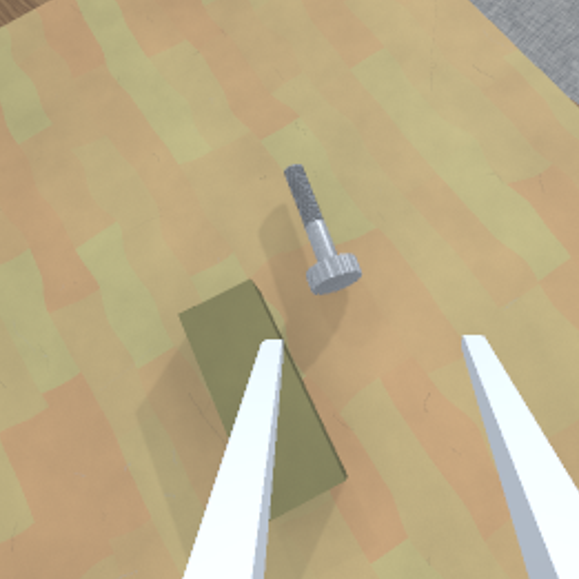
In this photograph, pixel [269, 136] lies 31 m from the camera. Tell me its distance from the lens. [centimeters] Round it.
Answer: 31 m can't be right. It looks like about 31 cm.
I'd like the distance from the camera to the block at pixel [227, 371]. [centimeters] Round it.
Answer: approximately 25 cm
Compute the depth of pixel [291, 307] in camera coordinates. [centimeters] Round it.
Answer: approximately 28 cm
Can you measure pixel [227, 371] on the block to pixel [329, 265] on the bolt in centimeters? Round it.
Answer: approximately 7 cm
